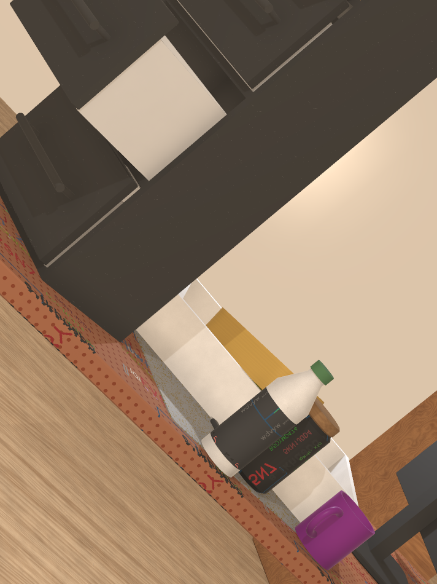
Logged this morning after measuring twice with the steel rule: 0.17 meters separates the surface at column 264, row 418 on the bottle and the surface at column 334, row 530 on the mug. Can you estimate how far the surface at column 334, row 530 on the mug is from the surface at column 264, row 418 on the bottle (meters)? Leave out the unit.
0.17
